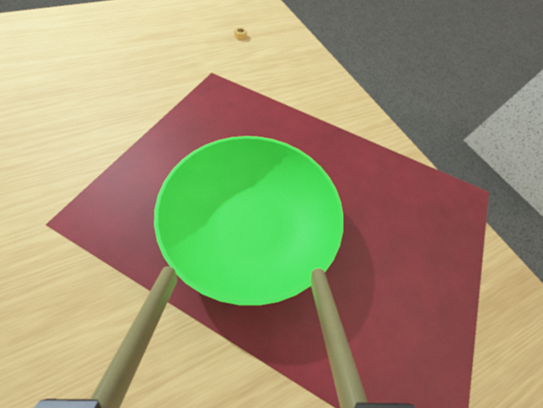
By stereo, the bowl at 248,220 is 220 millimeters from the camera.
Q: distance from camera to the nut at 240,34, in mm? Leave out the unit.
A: 356
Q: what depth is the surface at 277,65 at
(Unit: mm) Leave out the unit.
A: 342
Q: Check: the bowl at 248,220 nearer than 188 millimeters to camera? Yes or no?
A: No
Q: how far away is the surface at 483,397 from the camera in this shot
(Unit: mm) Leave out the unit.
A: 178
